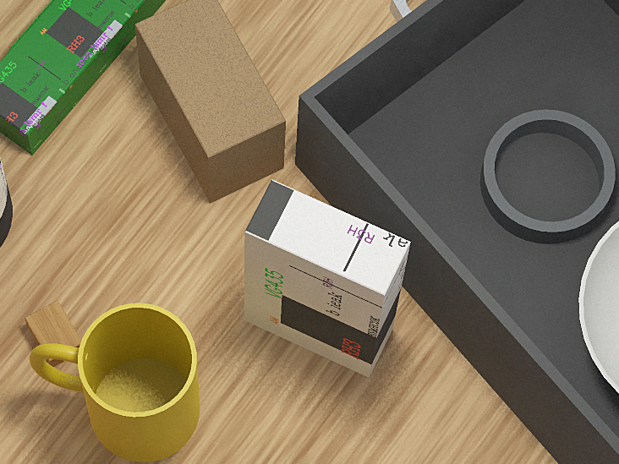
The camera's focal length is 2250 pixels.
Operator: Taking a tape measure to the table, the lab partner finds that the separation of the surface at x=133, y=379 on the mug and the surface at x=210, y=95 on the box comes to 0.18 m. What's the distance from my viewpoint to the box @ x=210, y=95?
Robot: 1.37 m.
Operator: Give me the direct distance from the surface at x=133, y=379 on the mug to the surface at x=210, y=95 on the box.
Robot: 0.18 m.
